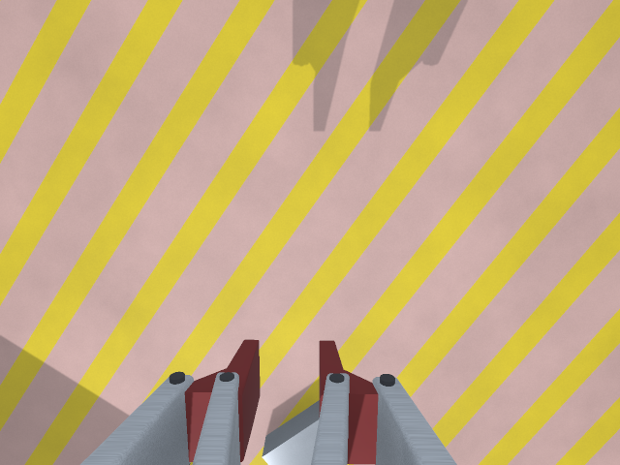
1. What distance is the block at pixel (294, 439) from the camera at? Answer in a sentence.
Its depth is about 23.7 cm.
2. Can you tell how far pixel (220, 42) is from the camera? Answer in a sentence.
The camera is 21.6 cm from pixel (220, 42).
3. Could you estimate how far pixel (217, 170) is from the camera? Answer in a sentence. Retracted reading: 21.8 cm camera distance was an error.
It's about 22.8 cm away.
